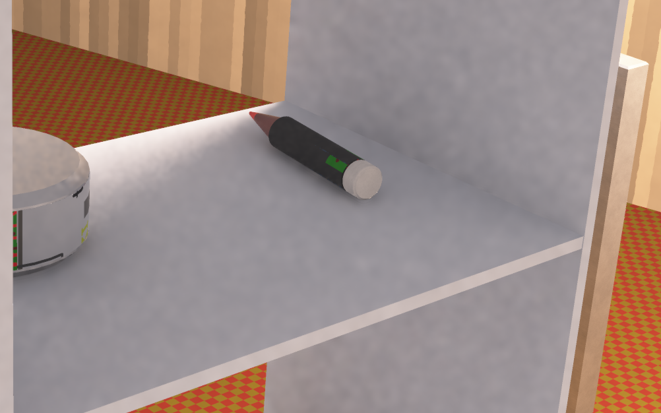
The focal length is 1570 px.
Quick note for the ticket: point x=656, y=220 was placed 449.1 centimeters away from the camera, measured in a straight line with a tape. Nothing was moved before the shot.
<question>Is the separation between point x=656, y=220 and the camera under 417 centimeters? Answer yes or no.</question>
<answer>No</answer>
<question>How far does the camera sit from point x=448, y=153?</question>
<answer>83.9 centimeters</answer>
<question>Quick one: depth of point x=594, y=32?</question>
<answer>74.8 centimeters</answer>
